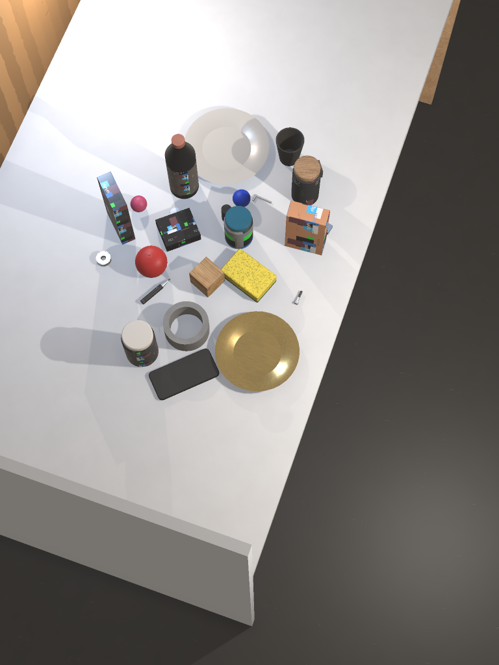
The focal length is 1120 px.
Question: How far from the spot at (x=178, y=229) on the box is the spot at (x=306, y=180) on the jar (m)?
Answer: 0.32 meters.

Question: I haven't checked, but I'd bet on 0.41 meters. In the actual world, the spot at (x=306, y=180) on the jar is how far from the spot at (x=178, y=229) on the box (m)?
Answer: 0.32 meters.

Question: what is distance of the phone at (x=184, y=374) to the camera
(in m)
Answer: 2.52 meters.

